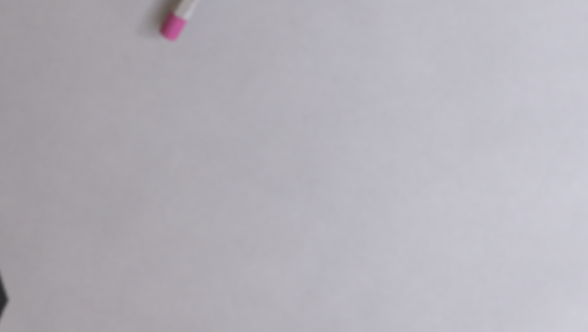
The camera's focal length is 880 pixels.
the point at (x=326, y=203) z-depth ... 45 cm
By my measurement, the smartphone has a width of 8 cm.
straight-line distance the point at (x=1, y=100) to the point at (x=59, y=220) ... 7 cm
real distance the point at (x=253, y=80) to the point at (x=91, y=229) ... 12 cm
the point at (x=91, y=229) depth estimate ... 45 cm
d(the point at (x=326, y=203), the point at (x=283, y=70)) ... 8 cm
